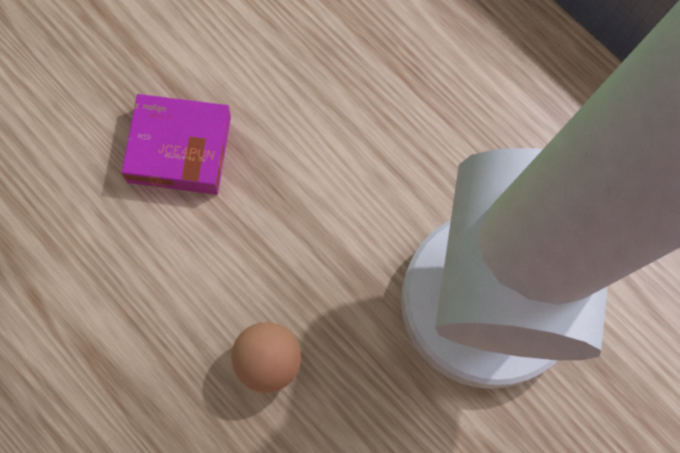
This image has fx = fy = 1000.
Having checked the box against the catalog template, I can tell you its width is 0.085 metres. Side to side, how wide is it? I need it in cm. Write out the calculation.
Physical size ≈ 8.5 cm (from the question)
No estimate is needed, so the answer is 8.5 cm.
